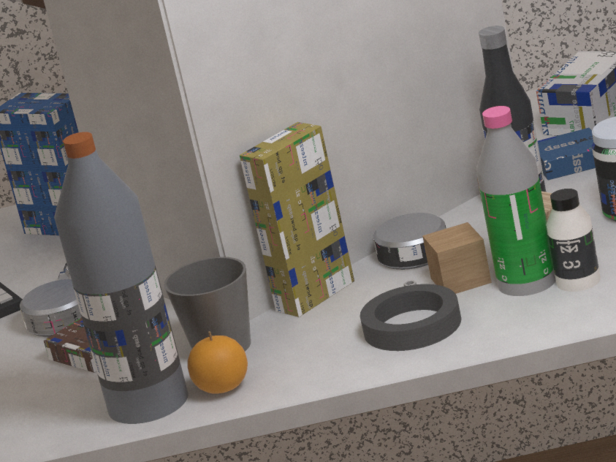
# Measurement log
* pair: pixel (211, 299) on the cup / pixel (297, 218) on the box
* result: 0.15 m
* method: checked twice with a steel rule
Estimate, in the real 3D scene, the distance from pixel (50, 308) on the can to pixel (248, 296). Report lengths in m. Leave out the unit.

0.24

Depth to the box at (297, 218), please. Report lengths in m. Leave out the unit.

2.48

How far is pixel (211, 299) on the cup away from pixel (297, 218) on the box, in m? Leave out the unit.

0.15

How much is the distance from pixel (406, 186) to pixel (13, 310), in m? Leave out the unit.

0.5

